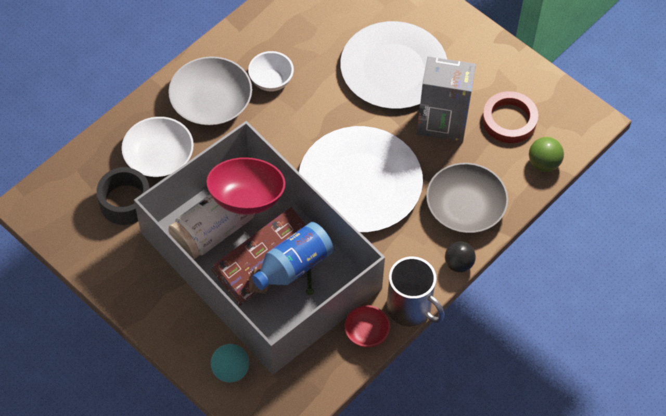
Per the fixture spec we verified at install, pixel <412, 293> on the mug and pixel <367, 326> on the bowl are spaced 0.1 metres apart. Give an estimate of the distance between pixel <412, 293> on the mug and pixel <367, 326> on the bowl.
0.1 metres.

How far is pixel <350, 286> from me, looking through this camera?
Approx. 2.32 metres.

